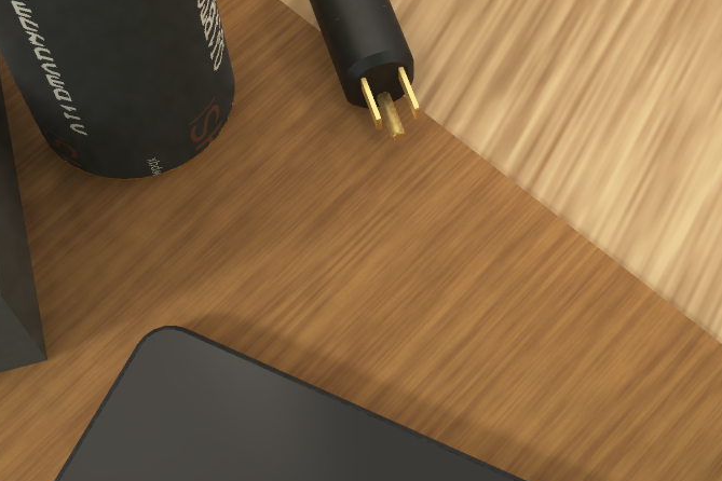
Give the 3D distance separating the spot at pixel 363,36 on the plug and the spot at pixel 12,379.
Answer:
6 inches.
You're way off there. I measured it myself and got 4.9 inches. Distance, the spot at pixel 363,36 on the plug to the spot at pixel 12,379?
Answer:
4.9 inches.
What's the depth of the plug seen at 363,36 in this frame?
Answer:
13.4 inches.
